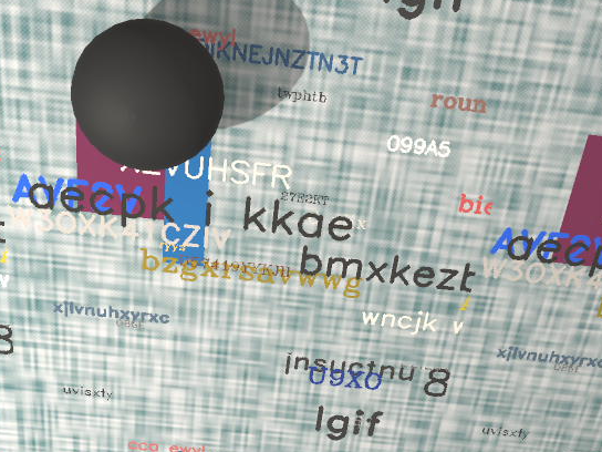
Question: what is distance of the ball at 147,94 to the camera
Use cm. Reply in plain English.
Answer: It's about 22.7cm away.

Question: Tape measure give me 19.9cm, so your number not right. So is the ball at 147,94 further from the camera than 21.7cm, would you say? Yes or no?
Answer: No.

